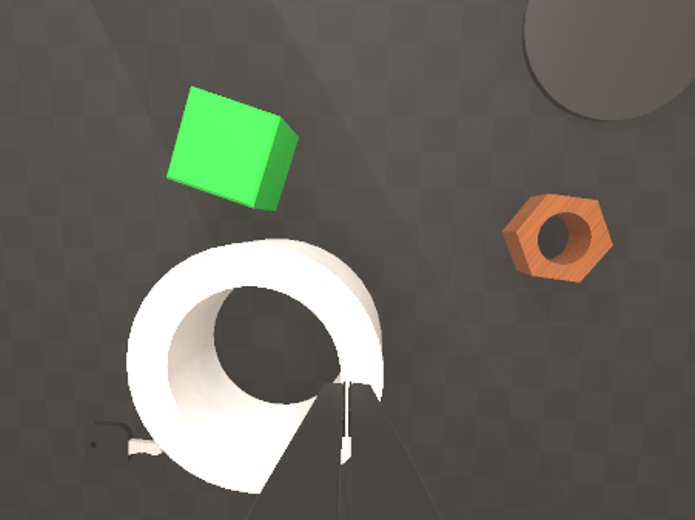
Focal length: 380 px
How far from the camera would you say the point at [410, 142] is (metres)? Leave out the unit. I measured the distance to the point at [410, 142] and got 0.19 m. 0.19
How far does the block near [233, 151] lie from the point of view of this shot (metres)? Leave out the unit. 0.16
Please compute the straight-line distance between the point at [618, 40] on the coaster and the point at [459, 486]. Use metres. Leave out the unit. 0.24
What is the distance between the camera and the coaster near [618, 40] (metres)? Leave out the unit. 0.18
